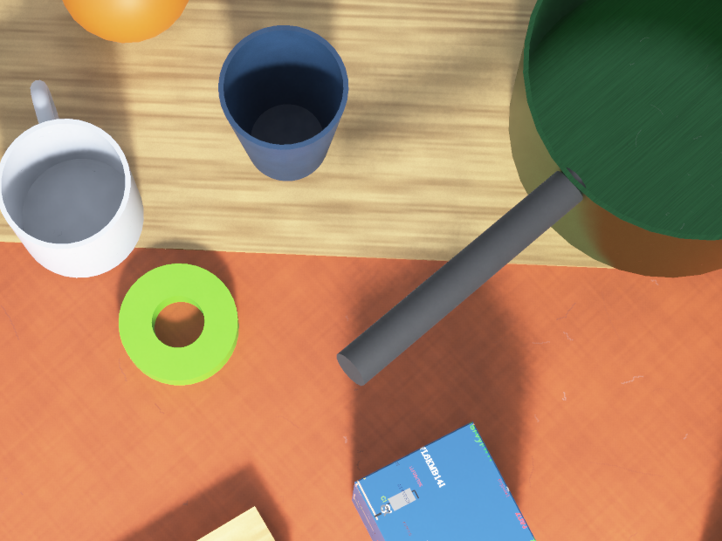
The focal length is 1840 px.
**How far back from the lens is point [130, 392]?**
about 111.8 cm

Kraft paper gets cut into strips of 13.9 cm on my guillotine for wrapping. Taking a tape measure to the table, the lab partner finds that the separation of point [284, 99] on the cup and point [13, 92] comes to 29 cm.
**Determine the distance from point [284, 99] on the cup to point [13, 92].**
29 cm

